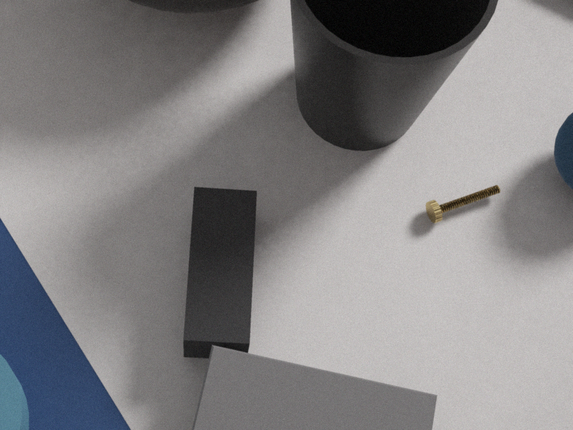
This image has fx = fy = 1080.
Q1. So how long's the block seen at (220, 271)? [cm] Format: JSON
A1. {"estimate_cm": 6}

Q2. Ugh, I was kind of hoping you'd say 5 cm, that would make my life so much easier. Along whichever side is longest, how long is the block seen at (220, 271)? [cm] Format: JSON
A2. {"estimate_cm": 6}

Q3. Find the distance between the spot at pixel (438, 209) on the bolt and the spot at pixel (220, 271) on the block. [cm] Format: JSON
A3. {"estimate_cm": 10}

